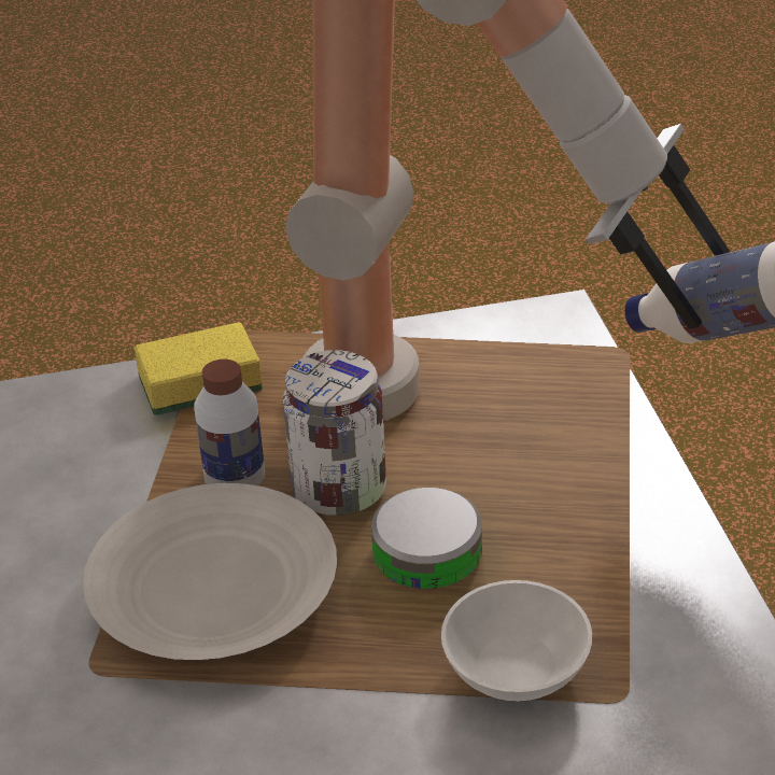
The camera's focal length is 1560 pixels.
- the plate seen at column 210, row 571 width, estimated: 18.6 centimetres
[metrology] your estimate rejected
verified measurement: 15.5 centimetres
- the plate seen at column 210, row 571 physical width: 15.5 centimetres
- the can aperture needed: 6.8 centimetres
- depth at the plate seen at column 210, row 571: 99.3 centimetres
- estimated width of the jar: 6.2 centimetres
